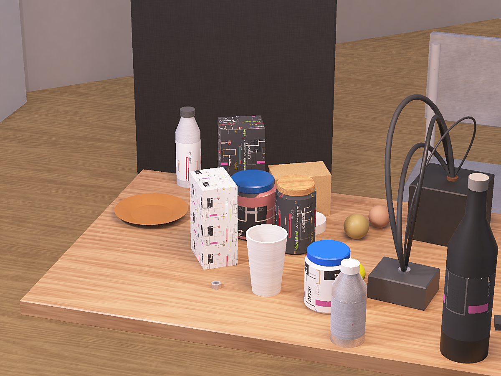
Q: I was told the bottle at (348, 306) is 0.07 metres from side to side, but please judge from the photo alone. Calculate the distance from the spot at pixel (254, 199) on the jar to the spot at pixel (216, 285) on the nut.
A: roughly 0.21 metres
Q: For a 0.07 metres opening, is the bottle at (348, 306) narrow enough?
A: Yep
